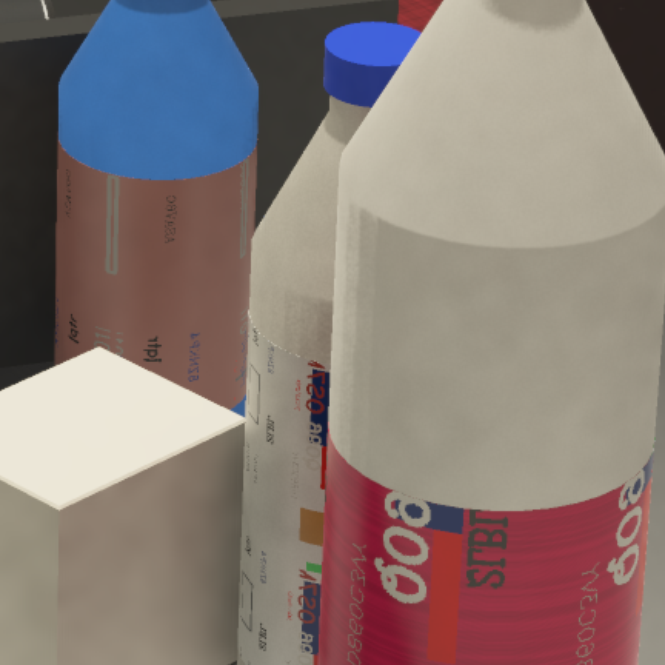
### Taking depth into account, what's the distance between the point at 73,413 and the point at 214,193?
0.4 ft

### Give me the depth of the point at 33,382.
5.2 ft

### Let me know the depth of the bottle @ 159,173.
5.5 ft

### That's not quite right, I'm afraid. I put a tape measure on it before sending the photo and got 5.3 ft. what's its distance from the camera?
5.3 ft

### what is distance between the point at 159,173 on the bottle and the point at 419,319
1 ft

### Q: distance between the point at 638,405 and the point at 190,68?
1 ft

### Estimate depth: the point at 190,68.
5.3 ft

